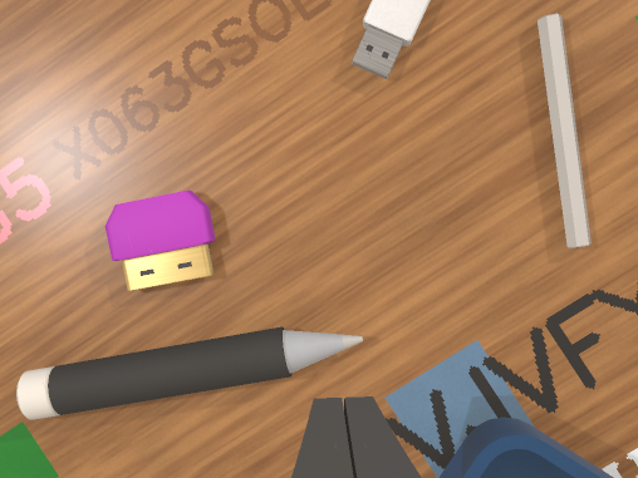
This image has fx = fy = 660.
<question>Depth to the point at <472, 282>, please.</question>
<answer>~213 mm</answer>
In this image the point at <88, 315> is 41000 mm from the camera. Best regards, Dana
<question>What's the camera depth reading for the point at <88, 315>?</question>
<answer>It looks closer to 219 mm, so I'd double-check that 41000 mm.</answer>
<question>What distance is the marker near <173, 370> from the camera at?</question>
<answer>~202 mm</answer>
